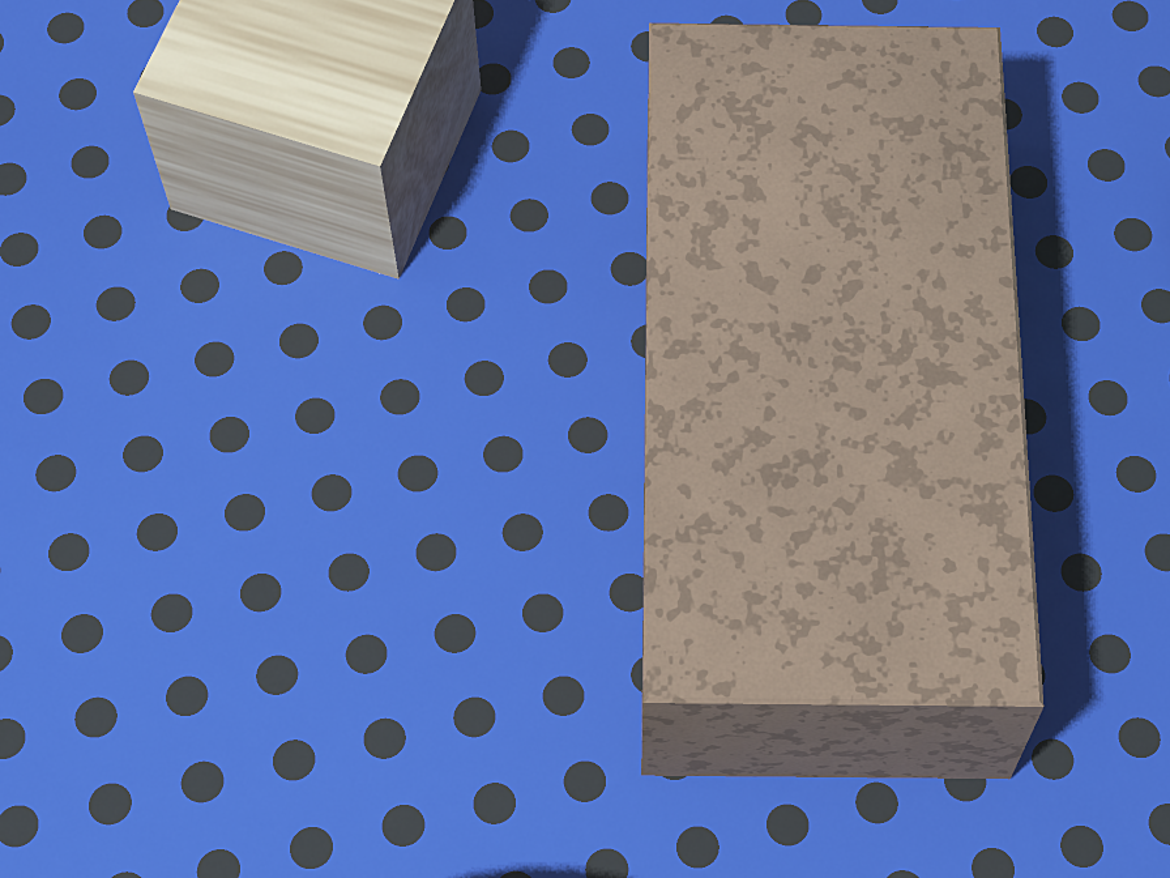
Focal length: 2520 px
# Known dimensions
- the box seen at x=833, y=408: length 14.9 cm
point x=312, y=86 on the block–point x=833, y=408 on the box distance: 12.2 cm.
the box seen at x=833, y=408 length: 14.9 cm.
